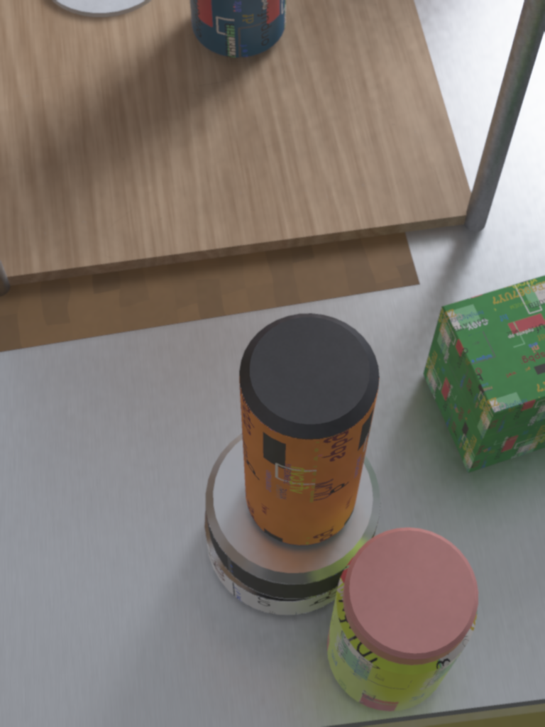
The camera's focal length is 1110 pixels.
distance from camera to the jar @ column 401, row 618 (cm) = 46.2
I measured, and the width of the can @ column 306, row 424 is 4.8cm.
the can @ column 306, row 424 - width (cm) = 4.8
